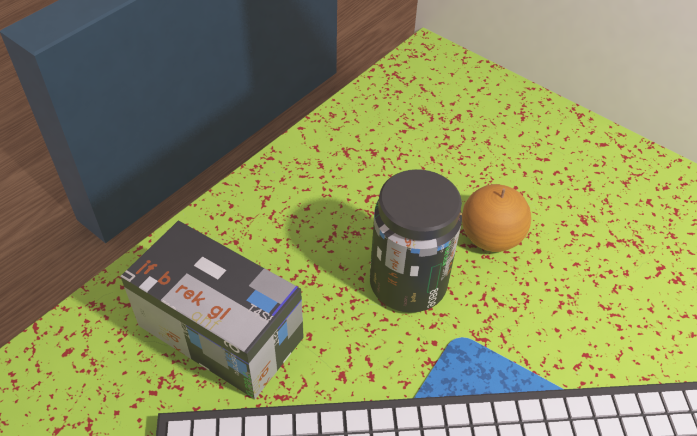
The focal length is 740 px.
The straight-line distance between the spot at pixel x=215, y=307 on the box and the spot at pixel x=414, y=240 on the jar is 6 in.
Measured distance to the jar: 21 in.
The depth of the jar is 21 in.
